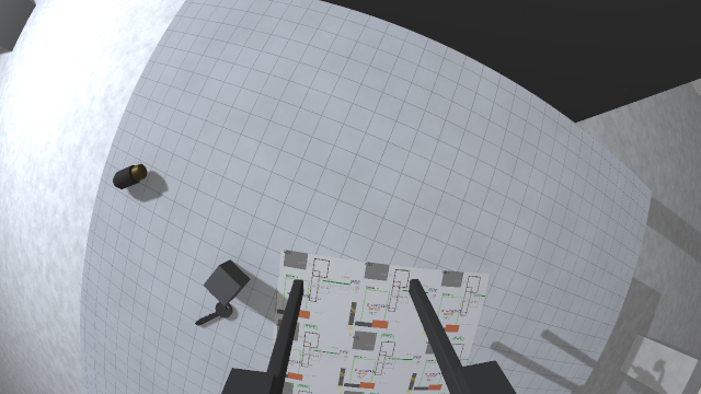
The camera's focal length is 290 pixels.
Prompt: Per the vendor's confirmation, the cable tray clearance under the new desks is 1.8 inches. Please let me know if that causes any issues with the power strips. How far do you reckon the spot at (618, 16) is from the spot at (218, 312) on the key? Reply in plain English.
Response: They're about 25.6 inches apart.

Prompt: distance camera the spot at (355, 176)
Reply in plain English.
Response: Looks like 10.3 inches.

